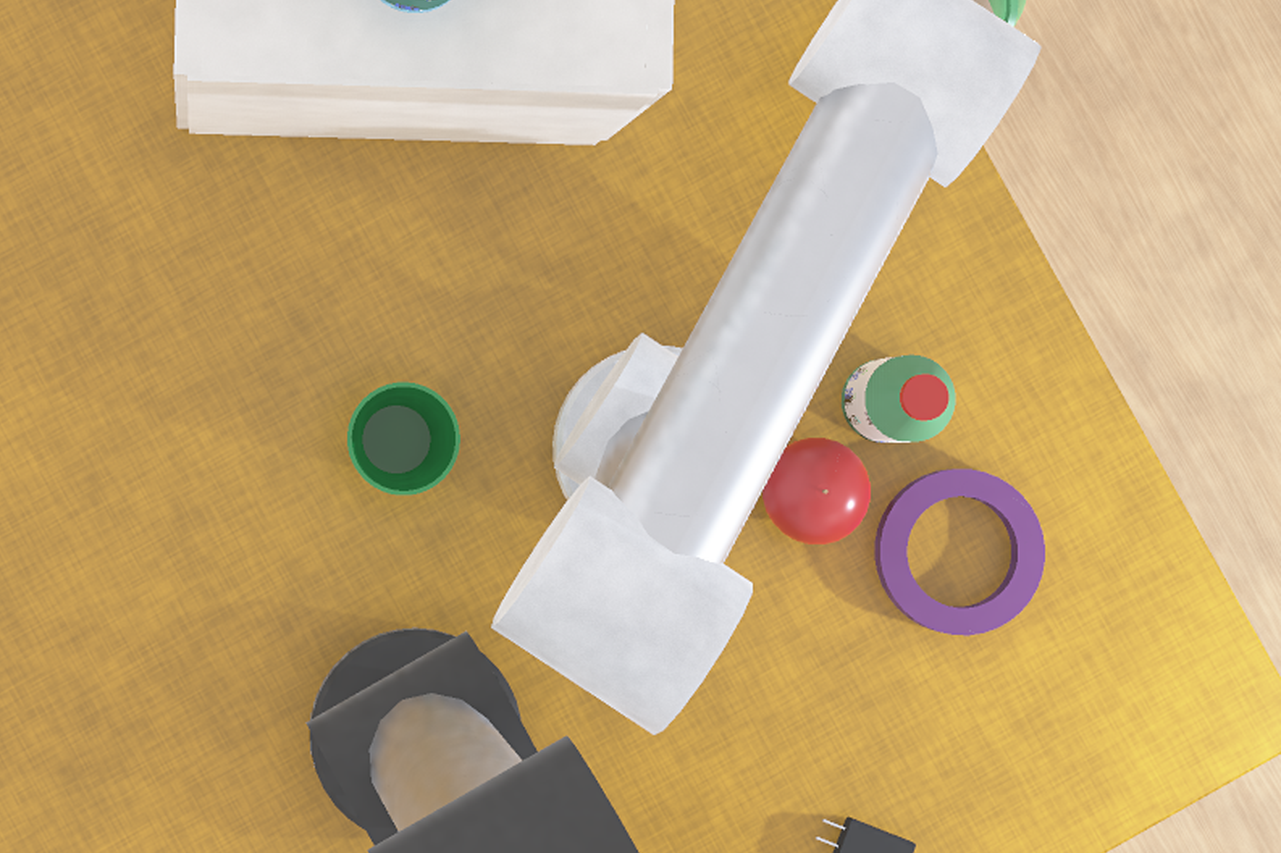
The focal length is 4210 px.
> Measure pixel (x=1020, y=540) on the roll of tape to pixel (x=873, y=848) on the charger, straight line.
From pixel (x=1020, y=540) on the roll of tape to pixel (x=873, y=848) on the charger it is 0.23 m.
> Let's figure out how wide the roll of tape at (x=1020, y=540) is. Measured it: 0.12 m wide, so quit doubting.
Edge to edge, the roll of tape at (x=1020, y=540) spans 0.12 m.
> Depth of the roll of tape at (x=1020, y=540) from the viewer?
The roll of tape at (x=1020, y=540) sits 2.97 m from the camera.
